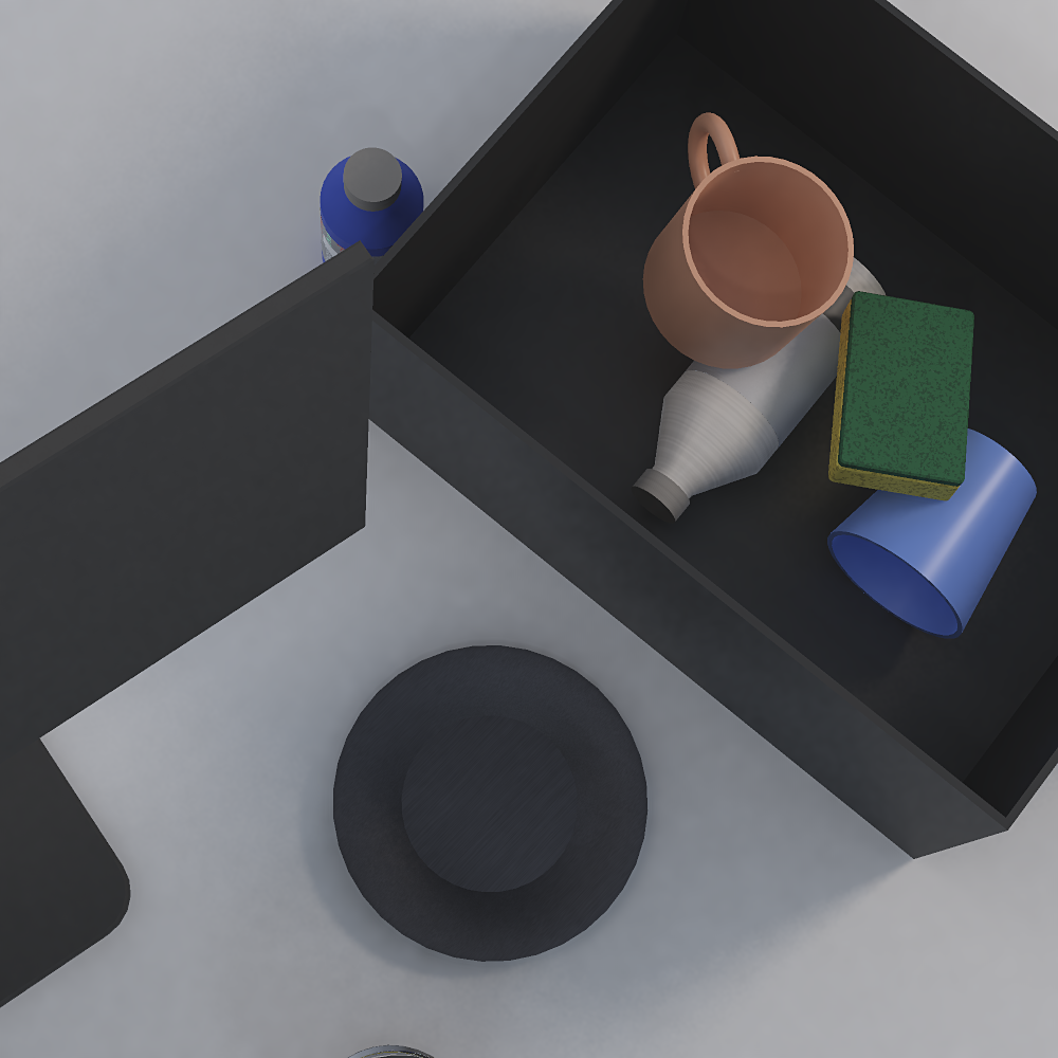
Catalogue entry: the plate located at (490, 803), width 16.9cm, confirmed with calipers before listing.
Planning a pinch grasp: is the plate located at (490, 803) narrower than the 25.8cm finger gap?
Yes
